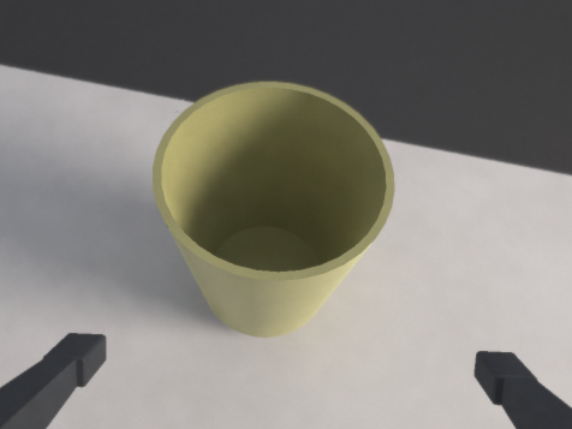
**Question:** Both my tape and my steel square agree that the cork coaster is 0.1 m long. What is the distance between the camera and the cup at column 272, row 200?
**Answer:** roughly 0.267 m

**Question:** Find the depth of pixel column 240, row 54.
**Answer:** roughly 1.197 m

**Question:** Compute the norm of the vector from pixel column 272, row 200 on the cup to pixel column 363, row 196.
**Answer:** roughly 0.059 m

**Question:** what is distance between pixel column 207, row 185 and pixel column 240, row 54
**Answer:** roughly 1.011 m

